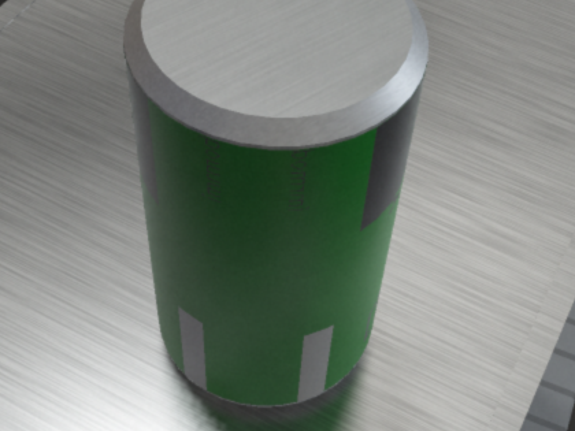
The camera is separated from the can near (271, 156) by 7.5 inches.
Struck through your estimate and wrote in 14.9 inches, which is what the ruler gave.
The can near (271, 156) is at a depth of 14.9 inches.
